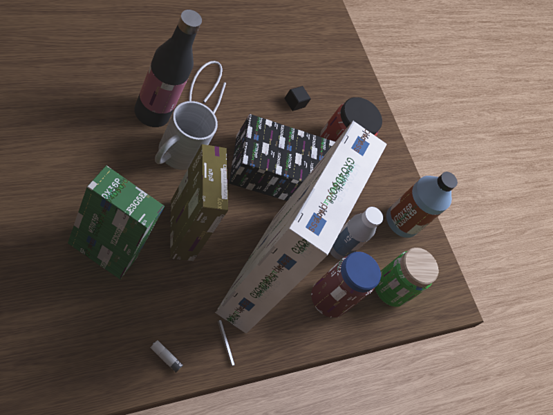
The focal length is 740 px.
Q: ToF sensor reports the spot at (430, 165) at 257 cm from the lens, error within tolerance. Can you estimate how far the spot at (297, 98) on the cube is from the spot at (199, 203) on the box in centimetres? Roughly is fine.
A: About 41 cm
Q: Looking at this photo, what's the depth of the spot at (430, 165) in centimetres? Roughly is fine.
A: 257 cm
